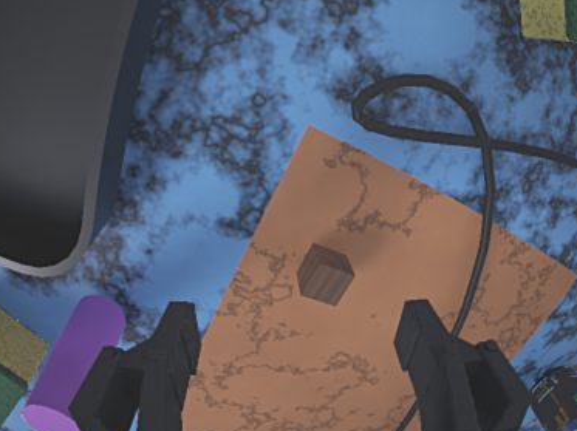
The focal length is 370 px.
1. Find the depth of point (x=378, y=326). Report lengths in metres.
0.204 metres
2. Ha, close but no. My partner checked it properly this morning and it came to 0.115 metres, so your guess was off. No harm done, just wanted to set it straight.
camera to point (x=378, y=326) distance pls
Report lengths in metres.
0.115 metres
